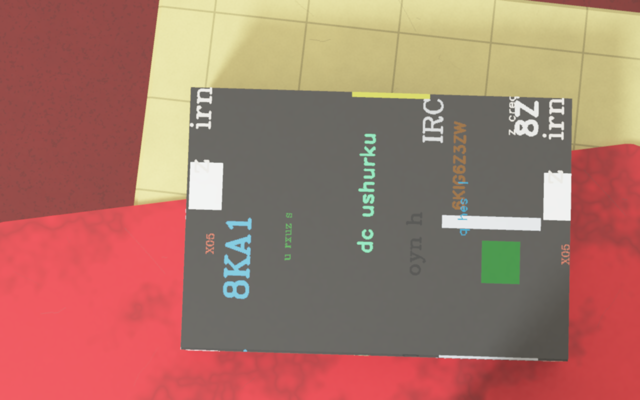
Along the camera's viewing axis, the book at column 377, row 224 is 77.2 centimetres out.
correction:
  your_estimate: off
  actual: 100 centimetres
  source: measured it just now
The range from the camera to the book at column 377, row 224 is 100 centimetres.
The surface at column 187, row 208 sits 100.1 centimetres from the camera.
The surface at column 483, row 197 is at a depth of 100.2 centimetres.
